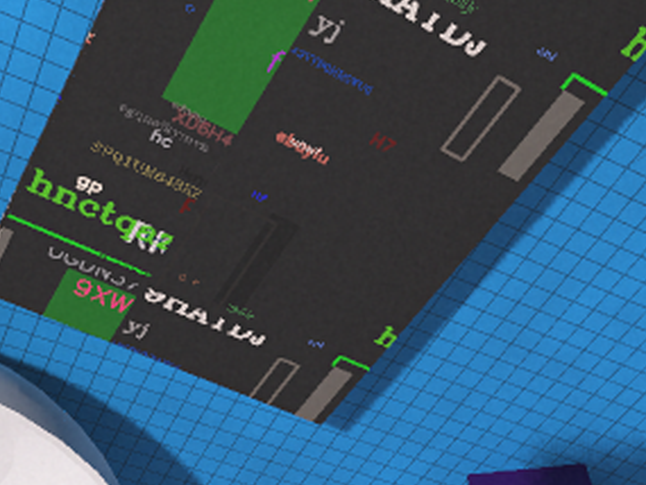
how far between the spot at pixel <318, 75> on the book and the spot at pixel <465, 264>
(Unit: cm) 9.8
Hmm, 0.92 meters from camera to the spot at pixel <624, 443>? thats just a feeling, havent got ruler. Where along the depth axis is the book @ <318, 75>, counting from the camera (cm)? 23.6
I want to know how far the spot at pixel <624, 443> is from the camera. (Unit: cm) 36
